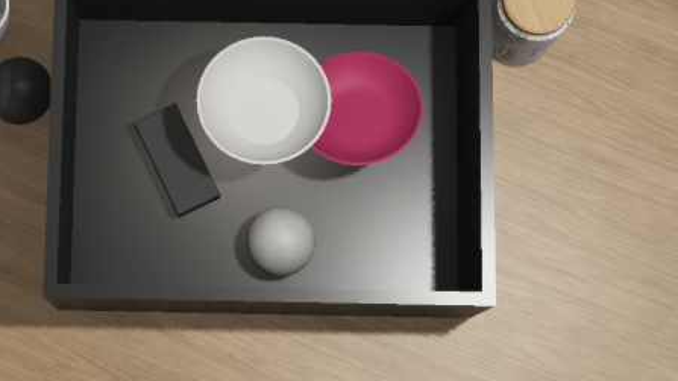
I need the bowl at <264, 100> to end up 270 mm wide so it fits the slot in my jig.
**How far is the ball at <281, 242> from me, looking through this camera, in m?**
Approximately 1.8m

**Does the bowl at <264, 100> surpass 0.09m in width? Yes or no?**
Yes

